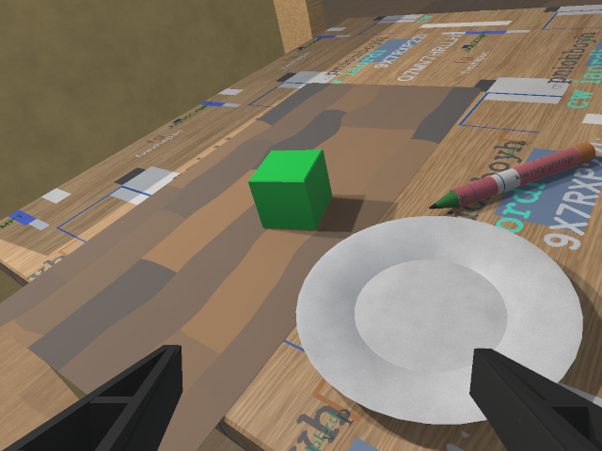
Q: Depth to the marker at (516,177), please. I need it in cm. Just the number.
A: 33
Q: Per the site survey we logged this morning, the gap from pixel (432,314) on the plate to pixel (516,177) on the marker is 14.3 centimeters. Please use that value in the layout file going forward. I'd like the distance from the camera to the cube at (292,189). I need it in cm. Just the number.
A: 33
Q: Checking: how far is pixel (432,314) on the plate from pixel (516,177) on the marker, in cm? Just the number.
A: 14.3
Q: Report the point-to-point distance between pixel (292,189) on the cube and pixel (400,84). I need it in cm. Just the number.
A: 30
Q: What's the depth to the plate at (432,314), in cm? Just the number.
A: 25.6
